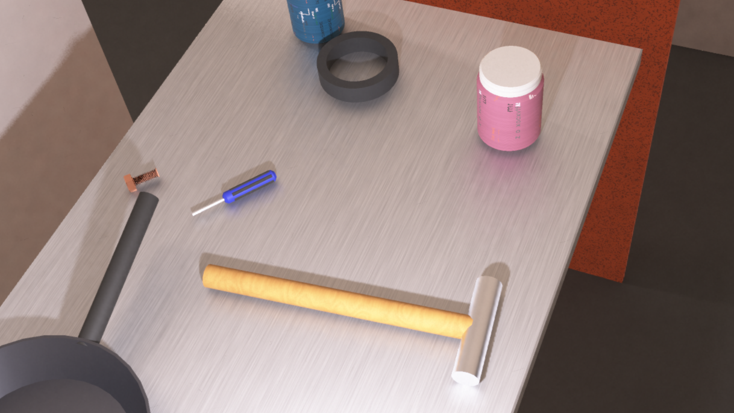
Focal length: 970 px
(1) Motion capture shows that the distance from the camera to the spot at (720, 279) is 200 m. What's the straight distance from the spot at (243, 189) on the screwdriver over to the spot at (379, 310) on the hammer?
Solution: 23.2 centimetres
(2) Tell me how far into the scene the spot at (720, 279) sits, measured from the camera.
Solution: Roughly 199.1 centimetres. The 200 m figure must have the wrong number or unit.
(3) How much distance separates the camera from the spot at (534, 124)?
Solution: 107.8 centimetres
